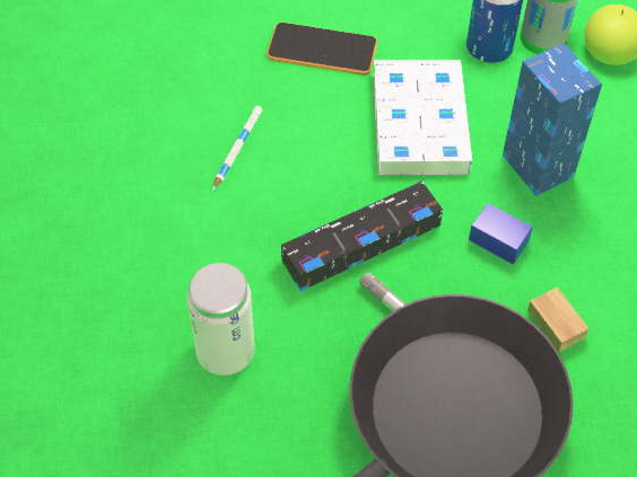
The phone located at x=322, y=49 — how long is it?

0.14 m

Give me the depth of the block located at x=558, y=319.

1.32 m

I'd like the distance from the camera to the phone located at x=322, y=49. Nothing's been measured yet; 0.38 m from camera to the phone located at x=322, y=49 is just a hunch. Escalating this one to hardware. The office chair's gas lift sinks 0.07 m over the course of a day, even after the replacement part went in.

1.59 m

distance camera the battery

1.34 m

